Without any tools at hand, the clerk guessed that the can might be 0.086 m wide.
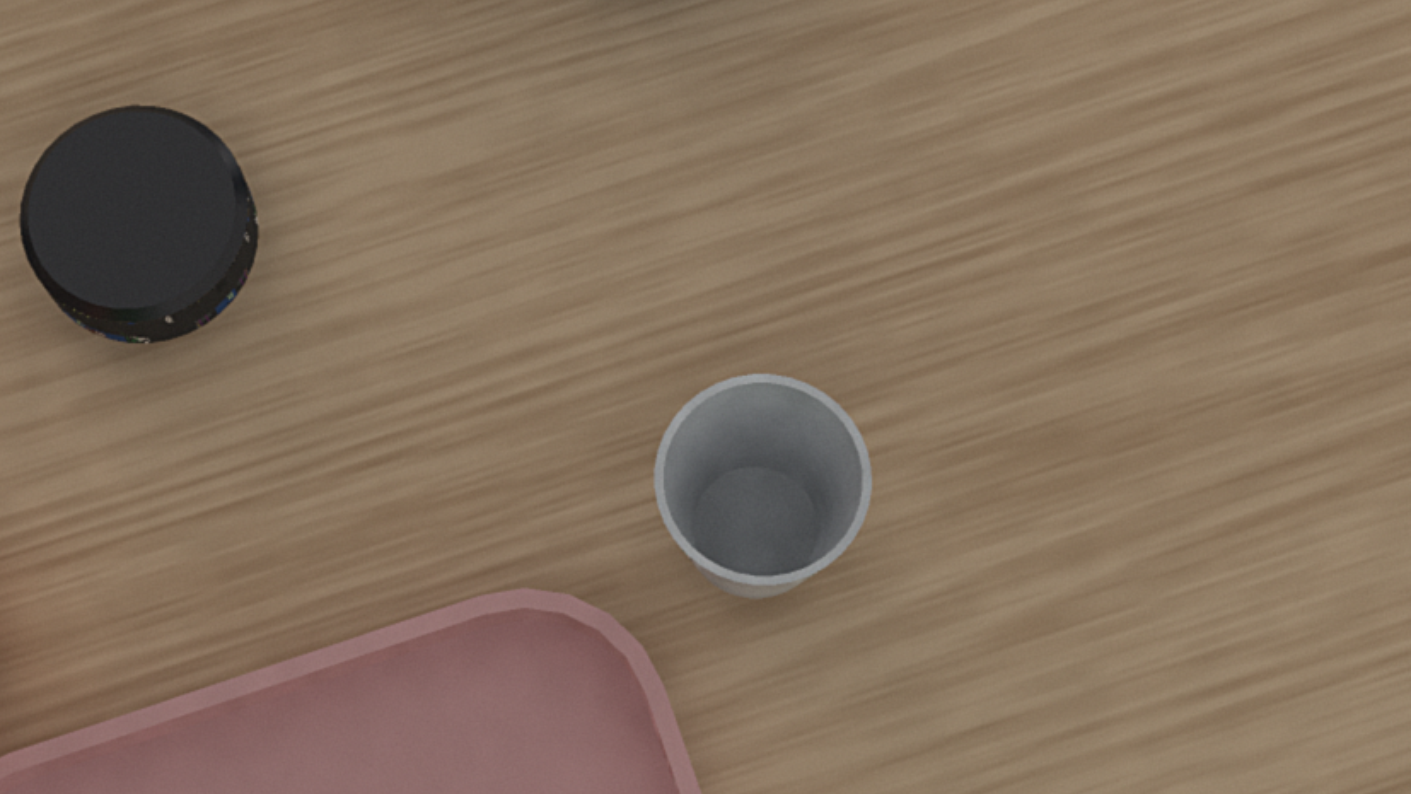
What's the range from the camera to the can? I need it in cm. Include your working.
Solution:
Real size ≈ 8.3 cm
Endpoints: (37, 276), (240, 174)
Apparent size = √((240 − 37)² + (276 − 174)²) = 227 px
Focal length ≈ 2670 px
Depth = focal length × real size / apparent size = 2670 × 8.3 / 227 = 97.6 cm
